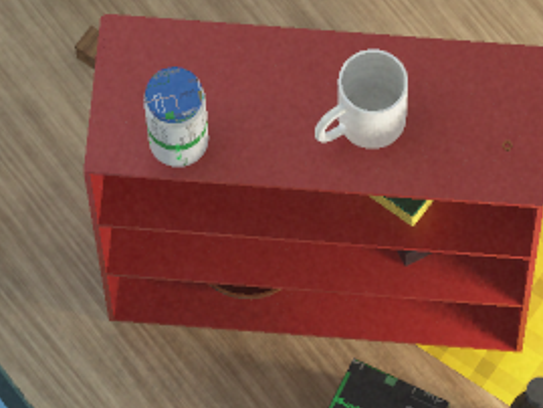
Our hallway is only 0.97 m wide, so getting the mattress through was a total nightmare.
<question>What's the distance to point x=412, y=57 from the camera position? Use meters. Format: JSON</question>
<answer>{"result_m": 3.93}</answer>
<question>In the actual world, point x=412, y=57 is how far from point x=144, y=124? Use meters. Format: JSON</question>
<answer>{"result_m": 0.29}</answer>
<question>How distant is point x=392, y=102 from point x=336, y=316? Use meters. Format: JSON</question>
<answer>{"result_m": 0.49}</answer>
